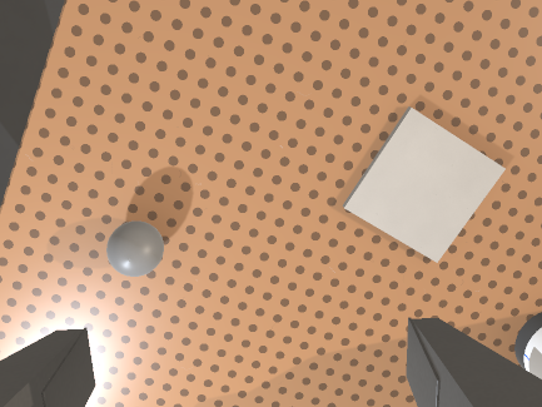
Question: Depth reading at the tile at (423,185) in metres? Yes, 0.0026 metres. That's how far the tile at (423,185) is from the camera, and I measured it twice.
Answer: Roughly 0.376 metres. The 0.0026 metres figure must have the wrong number or unit.

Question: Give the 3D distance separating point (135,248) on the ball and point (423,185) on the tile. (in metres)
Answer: approx. 0.215 metres

